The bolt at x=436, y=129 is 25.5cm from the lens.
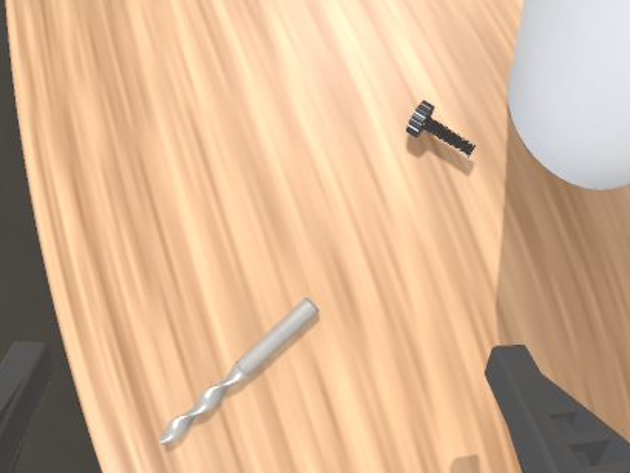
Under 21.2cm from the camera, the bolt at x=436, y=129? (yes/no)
No
